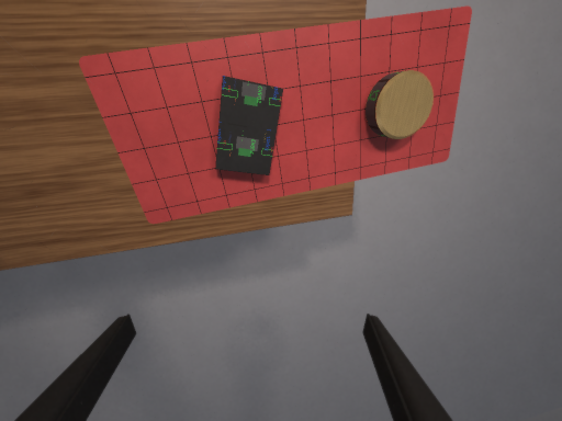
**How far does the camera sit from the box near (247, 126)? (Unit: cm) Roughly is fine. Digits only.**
31

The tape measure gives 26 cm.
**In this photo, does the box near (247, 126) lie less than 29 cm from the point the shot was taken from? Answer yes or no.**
yes

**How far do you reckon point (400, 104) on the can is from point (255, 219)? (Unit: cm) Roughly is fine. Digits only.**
22

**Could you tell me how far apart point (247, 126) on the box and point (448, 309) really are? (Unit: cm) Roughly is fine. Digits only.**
214

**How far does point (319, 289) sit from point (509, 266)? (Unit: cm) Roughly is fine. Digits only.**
141

